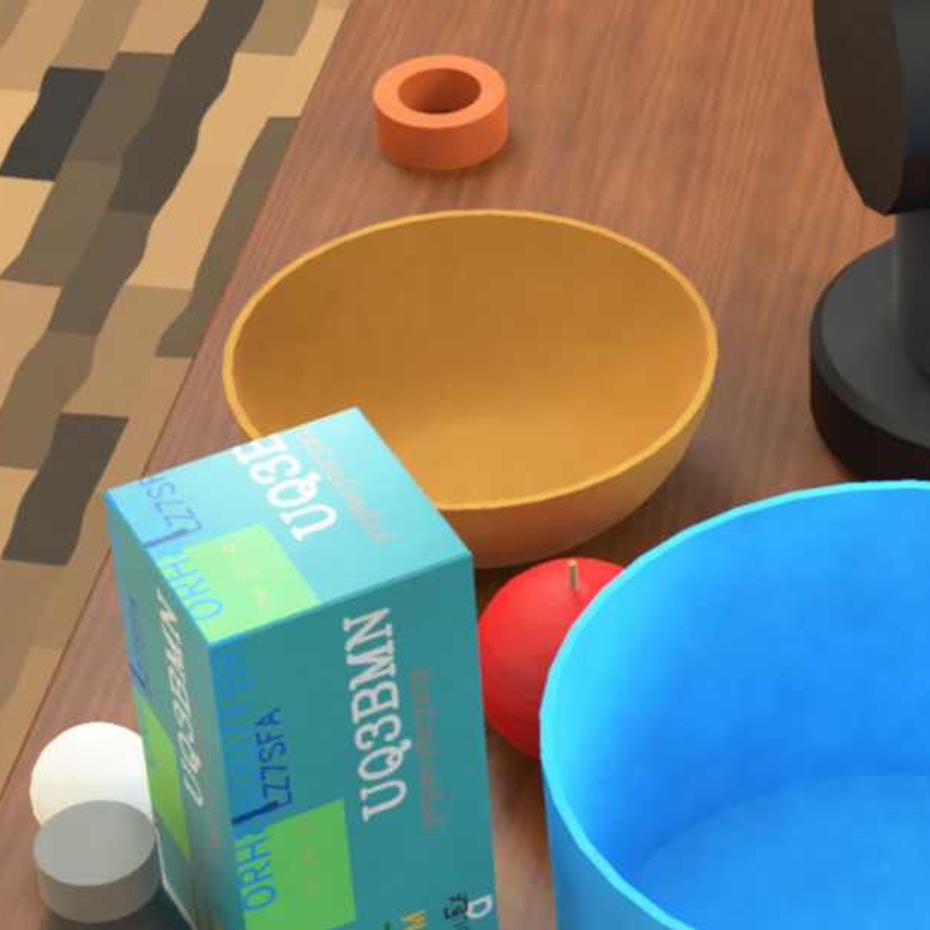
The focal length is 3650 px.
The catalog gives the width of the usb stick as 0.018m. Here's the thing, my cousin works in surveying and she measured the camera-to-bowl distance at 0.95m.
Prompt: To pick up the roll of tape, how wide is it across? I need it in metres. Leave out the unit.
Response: 0.04

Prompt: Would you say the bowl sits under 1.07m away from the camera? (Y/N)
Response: Y.

